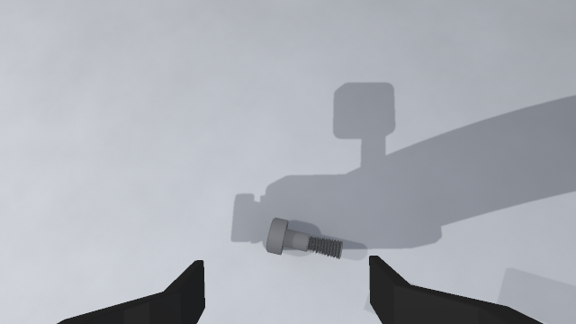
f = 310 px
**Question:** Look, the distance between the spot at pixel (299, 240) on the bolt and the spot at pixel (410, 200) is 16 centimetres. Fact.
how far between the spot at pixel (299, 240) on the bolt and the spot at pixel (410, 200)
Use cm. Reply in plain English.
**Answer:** Straight line: 16 centimetres.

